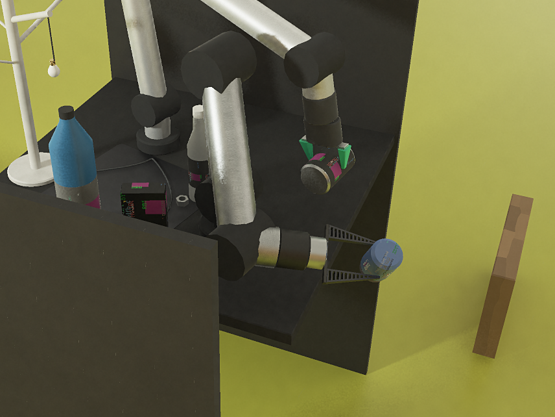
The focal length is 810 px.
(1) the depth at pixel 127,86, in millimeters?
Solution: It's 2302 millimeters away.
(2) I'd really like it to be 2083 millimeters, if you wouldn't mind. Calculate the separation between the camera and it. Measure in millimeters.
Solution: About 2302 millimeters.
